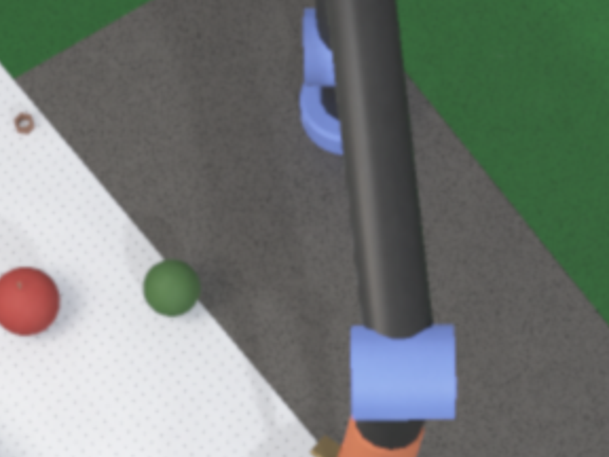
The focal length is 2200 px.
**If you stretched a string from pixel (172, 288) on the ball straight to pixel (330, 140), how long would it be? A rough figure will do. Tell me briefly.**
Around 0.2m, point to point.

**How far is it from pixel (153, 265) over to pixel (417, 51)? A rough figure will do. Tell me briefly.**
approx 1.2m

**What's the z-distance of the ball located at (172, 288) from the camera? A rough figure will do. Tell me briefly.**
Approximately 2.1m.

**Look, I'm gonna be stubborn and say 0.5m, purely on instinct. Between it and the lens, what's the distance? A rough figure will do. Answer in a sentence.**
The ball located at (172, 288) sits about 2.1m away.

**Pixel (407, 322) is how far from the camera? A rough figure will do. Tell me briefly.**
Roughly 1.7m from the viewpoint.

